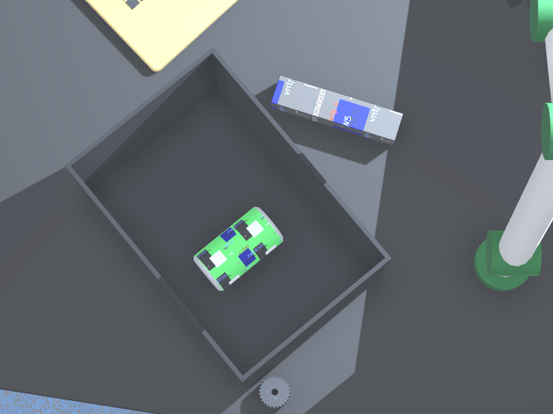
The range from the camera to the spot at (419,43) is 7.9 ft.
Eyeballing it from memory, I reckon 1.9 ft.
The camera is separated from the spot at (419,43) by 7.9 ft.
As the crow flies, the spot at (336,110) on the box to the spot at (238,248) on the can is 0.8 ft.
